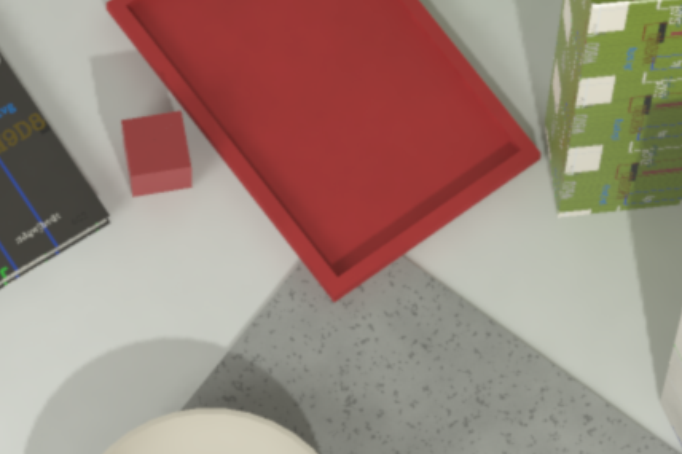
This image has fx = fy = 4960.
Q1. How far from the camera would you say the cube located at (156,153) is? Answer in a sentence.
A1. The range from the camera to the cube located at (156,153) is 2.61 m.

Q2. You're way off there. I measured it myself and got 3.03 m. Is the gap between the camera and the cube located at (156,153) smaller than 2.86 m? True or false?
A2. false

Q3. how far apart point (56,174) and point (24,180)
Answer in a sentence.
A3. Measured point to point, point (56,174) and point (24,180) are 0.02 m apart.

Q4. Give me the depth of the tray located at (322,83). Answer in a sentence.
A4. Relative to the camera, the tray located at (322,83) sits at a depth of 3.08 m.

